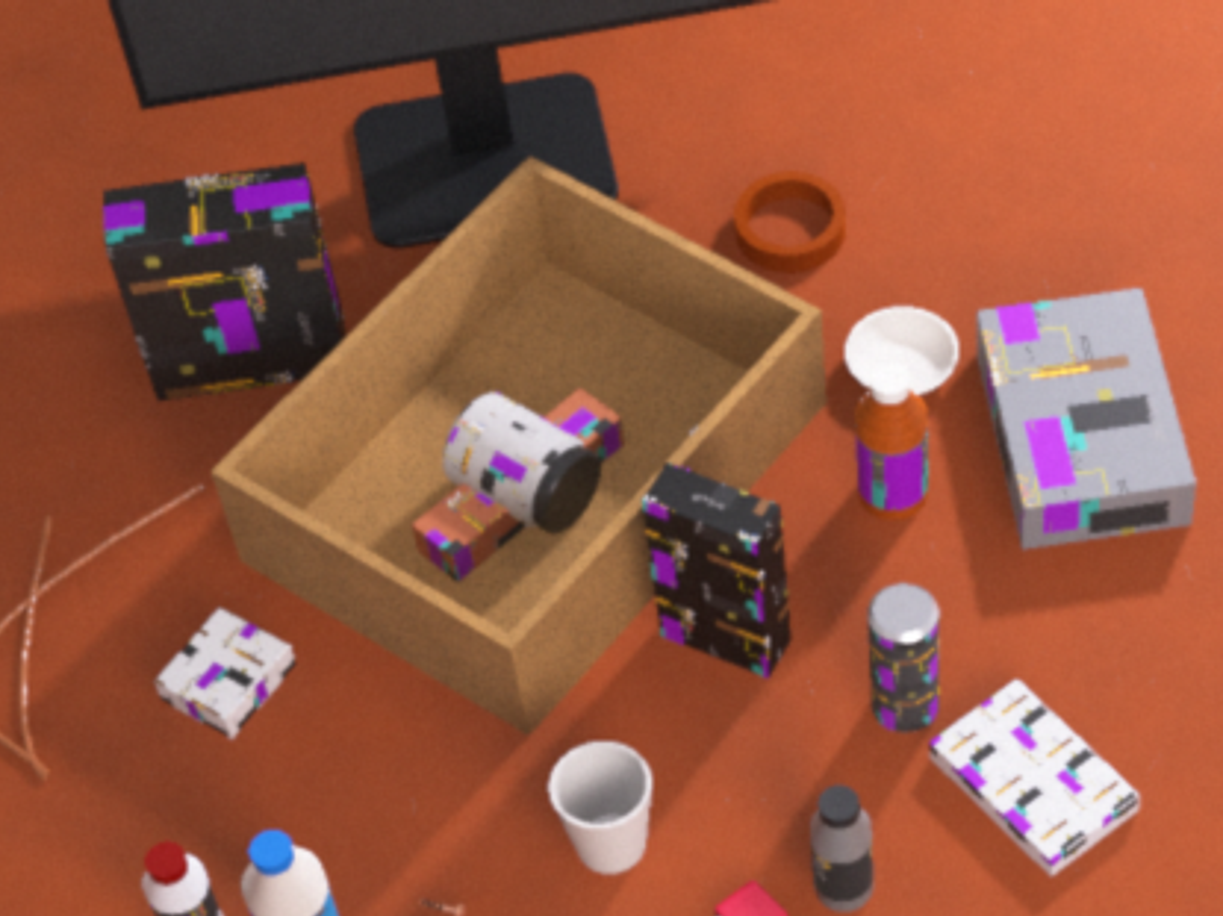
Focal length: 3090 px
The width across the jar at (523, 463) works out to 0.07 m.
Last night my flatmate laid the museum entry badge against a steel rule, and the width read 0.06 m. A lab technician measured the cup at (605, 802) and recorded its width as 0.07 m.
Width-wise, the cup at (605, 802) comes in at 0.07 m.
